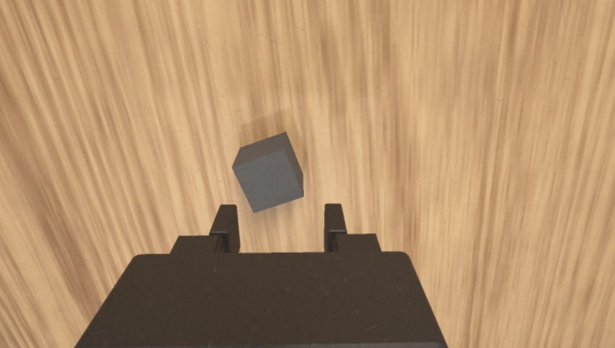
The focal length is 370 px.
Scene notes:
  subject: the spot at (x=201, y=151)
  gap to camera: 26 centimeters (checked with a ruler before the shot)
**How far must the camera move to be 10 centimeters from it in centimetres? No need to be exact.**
16

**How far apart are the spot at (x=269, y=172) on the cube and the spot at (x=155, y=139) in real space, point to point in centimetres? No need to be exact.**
9

